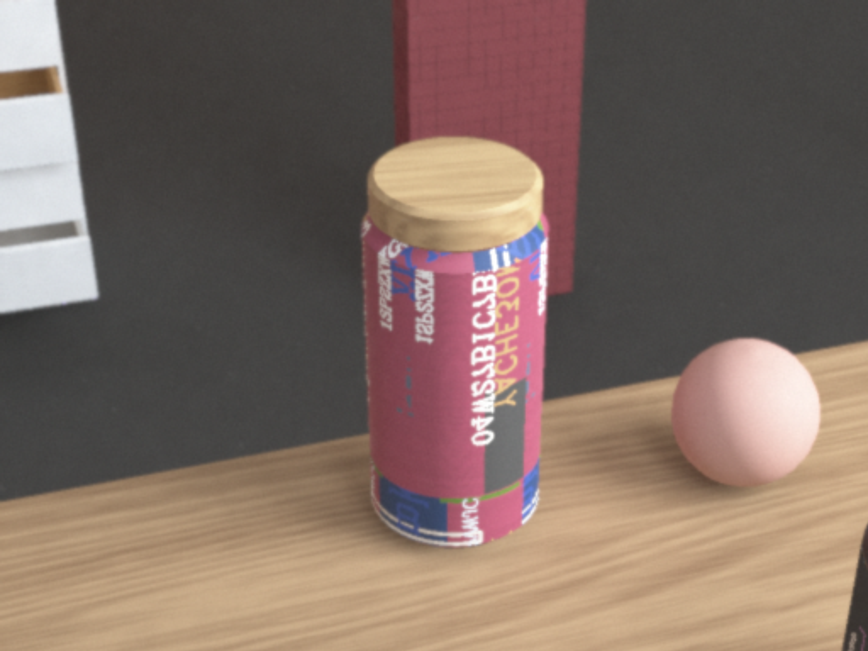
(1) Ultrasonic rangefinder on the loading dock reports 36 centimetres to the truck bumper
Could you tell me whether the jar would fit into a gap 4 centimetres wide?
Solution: No.
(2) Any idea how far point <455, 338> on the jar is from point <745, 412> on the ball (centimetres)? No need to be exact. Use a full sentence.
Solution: A straight line from point <455, 338> on the jar to point <745, 412> on the ball would be 12 centimetres long.
